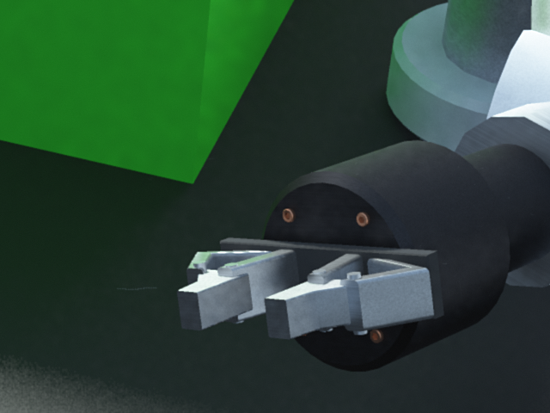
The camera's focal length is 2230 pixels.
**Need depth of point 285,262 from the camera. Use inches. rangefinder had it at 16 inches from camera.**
16 inches

